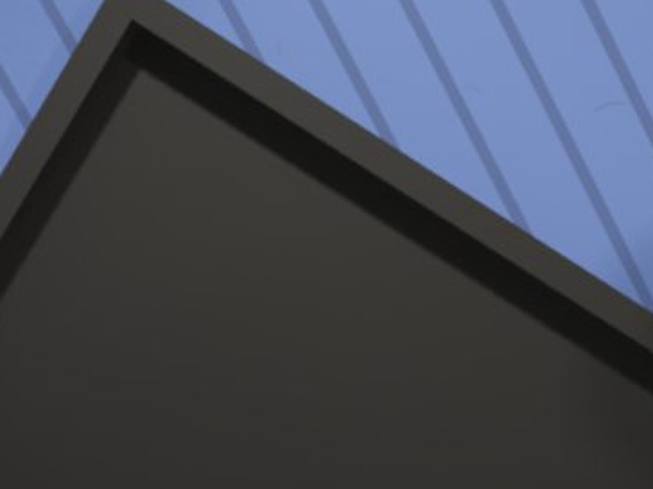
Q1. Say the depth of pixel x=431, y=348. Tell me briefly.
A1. The depth is 22.1 cm.

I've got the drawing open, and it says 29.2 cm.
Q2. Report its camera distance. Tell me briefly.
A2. That's given as 29.2 cm.

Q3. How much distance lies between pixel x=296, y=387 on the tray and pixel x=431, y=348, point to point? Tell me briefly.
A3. It comes to 4.5 cm.

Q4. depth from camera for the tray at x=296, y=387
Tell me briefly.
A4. 29 cm.

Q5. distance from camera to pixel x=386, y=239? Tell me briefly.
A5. The camera is 28.6 cm from pixel x=386, y=239.

